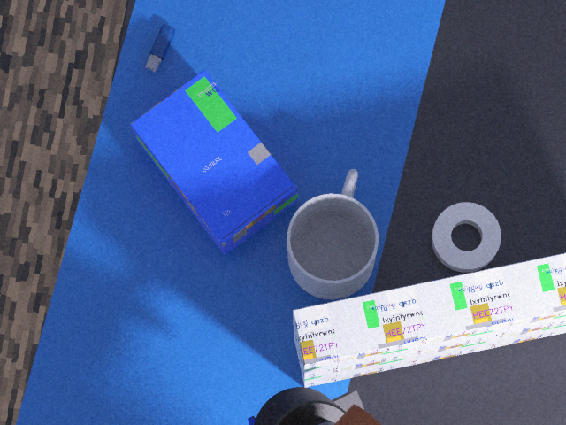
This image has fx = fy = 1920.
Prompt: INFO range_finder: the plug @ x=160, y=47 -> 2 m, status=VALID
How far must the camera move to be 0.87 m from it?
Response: 1.13 m.

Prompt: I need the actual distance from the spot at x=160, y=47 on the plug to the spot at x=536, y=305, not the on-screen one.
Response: 0.5 m.

